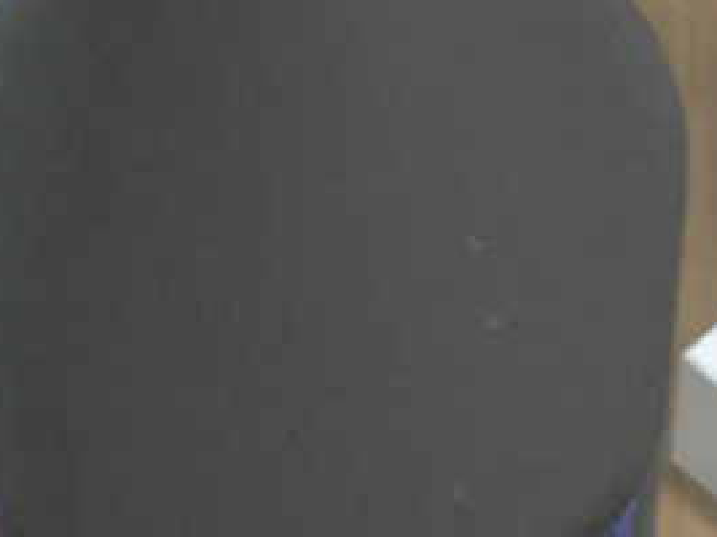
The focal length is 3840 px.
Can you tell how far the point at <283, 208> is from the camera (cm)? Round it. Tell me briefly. Depth: 35 centimetres.
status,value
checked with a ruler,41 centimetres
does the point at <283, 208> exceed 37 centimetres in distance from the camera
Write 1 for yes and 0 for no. 1
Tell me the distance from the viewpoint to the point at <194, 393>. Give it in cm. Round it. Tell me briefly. Depth: 42 centimetres.
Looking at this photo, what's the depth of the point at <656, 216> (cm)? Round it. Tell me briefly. Depth: 44 centimetres.
